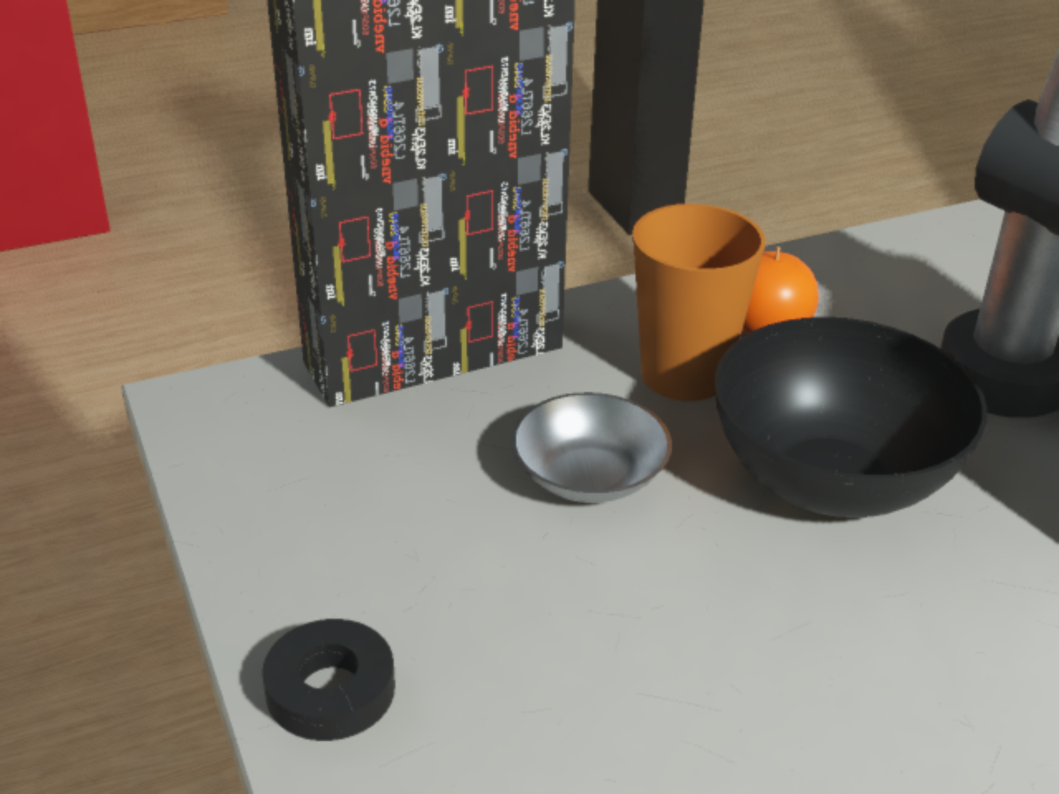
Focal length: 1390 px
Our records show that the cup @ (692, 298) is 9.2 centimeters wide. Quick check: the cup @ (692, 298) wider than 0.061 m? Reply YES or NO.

YES.

